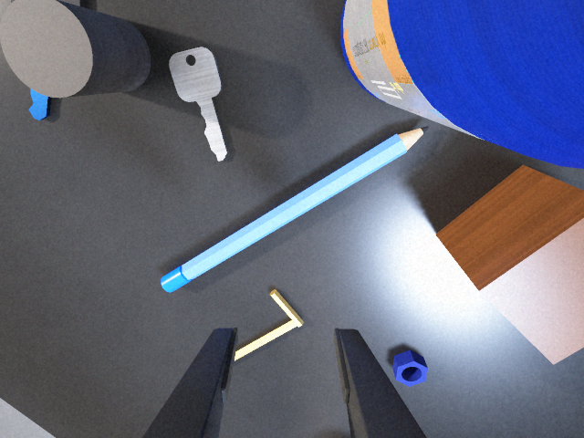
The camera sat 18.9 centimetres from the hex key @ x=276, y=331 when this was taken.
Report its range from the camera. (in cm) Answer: The depth is 18.9 centimetres.
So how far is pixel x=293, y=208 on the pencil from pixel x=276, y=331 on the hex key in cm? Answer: 7.4 centimetres
